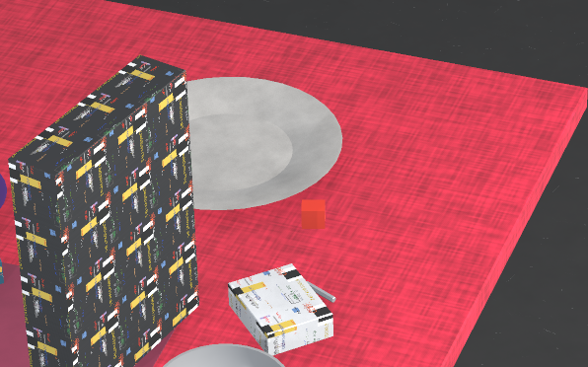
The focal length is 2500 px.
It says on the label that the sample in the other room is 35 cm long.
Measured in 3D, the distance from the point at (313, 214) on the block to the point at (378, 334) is 19 cm.
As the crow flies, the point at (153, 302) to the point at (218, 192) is 26 cm.
